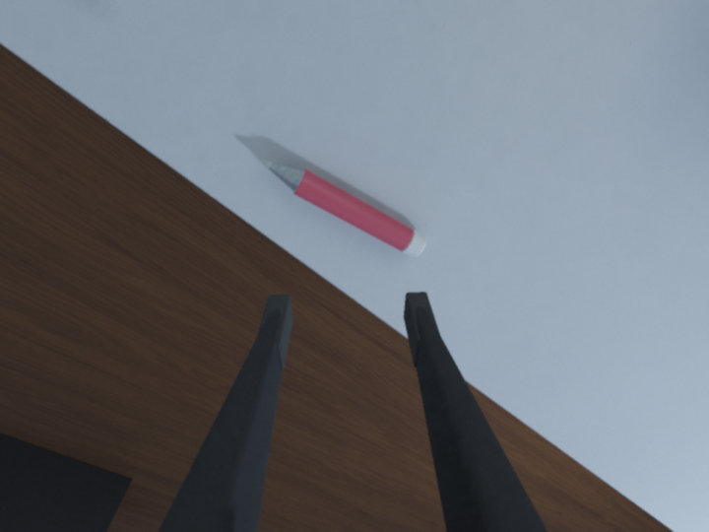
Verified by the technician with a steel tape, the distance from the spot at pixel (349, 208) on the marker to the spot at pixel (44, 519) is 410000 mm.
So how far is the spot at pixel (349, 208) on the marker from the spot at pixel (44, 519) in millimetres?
410000 mm can't be right. It looks like about 1920 mm.
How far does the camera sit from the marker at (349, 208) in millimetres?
About 181 mm.
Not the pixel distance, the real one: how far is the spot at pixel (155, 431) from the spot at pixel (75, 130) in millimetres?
About 1156 mm.
